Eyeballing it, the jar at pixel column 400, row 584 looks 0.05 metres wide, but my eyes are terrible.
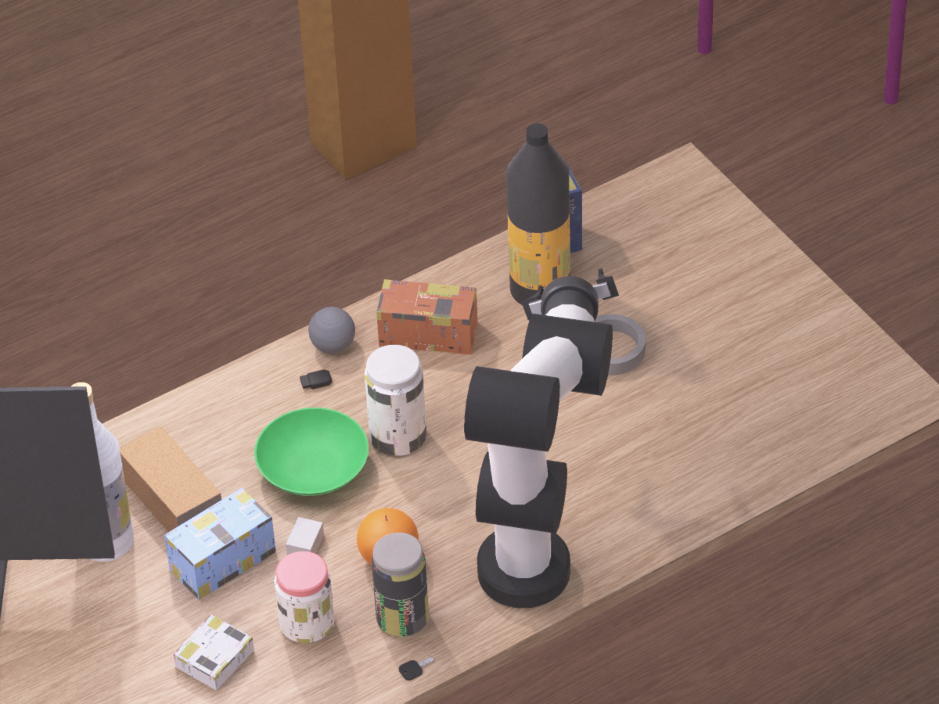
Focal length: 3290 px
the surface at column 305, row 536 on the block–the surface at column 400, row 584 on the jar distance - 0.22 metres
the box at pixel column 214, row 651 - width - 0.09 metres
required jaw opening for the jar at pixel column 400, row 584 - 0.07 metres
